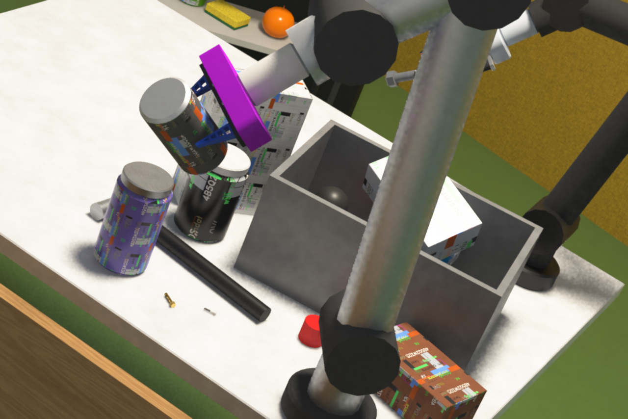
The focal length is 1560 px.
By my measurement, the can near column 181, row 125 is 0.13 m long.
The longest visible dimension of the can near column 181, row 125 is 0.13 m.
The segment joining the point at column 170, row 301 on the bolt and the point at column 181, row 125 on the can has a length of 0.46 m.
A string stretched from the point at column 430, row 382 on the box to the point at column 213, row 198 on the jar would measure 0.44 m.
